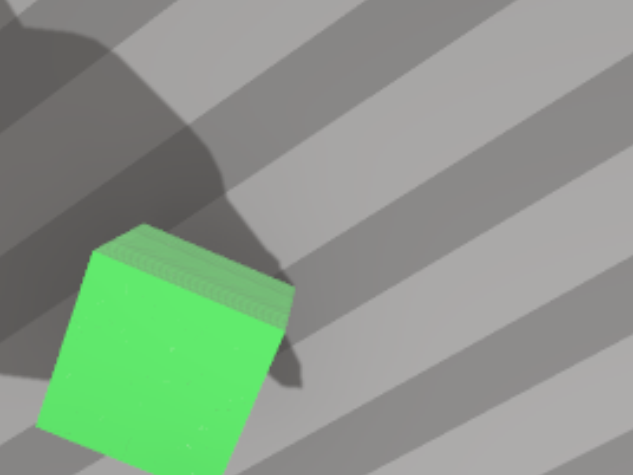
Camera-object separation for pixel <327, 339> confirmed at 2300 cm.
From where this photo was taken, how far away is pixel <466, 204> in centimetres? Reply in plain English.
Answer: Estimated at 18.6 cm.
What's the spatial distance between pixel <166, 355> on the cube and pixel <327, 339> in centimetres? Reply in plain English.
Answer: Somewhere around 5.3 cm.
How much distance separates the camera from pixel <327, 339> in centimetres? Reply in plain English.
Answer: I think there's been a mix-up: it looks like 19.2 cm, not 2300 cm.
